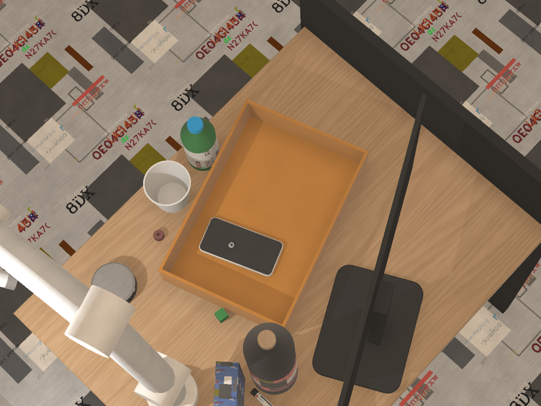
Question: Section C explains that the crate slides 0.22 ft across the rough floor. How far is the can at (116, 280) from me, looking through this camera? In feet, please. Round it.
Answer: 8

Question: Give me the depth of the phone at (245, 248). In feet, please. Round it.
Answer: 8

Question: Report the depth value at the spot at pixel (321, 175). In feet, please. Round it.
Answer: 8

